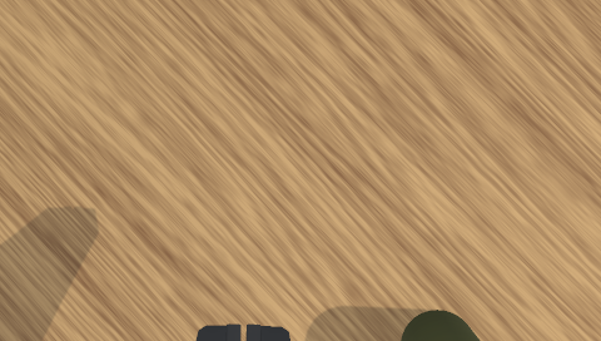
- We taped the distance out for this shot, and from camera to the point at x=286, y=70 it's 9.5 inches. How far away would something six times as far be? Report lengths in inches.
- 57 inches.
